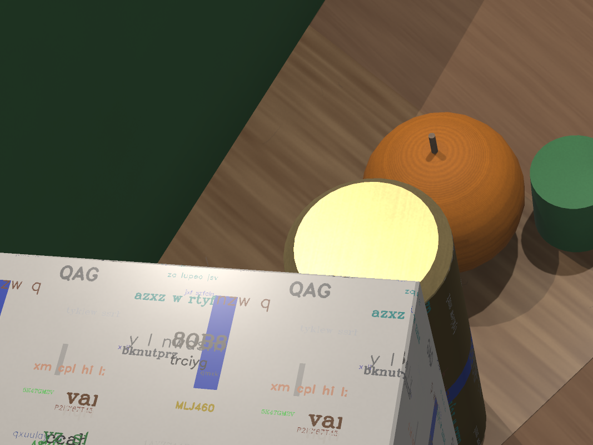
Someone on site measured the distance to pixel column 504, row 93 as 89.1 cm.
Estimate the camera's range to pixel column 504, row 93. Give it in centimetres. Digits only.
89.1
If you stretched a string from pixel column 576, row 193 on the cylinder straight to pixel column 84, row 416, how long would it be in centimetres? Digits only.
36.7
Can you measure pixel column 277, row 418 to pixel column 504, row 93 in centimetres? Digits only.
43.9
